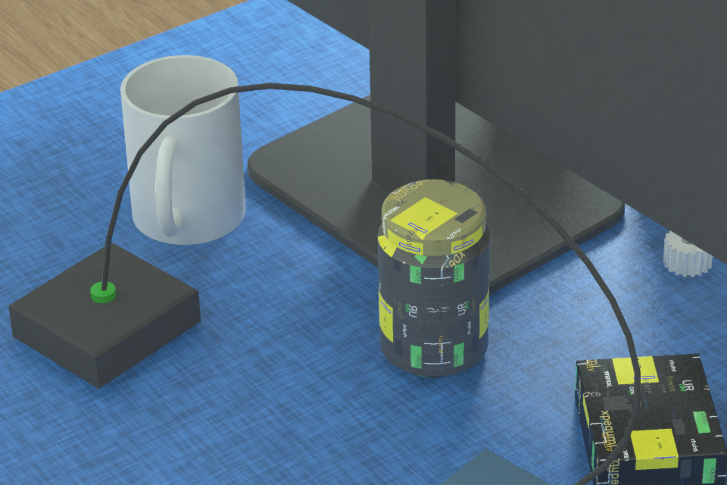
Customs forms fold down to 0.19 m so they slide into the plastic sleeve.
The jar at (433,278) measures 0.06 m across.
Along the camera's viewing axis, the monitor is 1.45 m out.
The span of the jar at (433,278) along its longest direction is 0.12 m.
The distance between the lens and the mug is 1.51 m.
